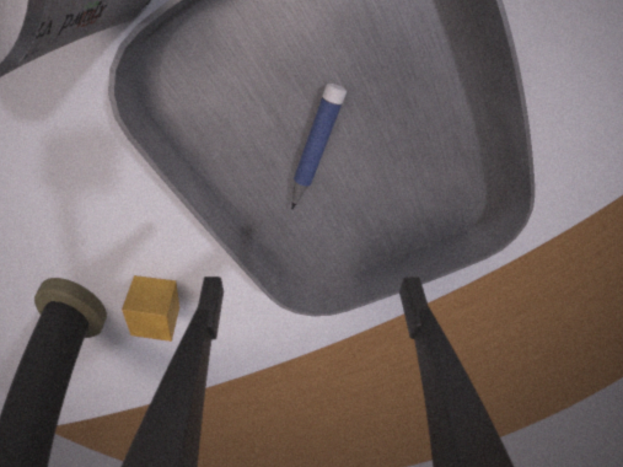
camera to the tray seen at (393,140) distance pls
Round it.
24 centimetres
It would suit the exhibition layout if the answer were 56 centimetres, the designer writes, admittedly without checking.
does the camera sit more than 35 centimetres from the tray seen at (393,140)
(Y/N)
N
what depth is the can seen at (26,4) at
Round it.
6 centimetres
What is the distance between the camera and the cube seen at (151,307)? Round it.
29 centimetres
